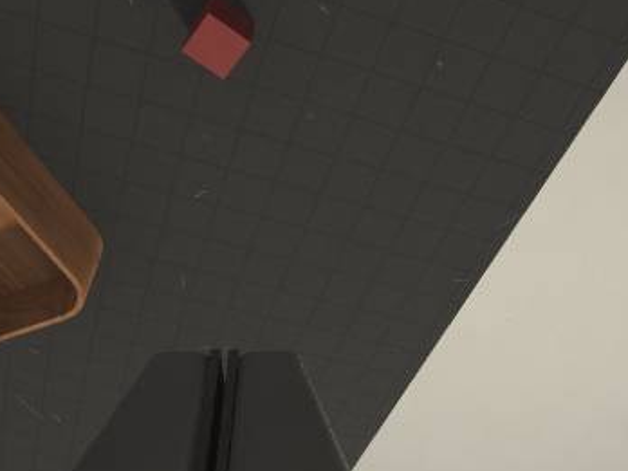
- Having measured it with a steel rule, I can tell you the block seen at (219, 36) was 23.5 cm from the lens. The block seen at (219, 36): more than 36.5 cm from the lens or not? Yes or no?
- no
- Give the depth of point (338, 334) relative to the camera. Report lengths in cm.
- about 35.4 cm
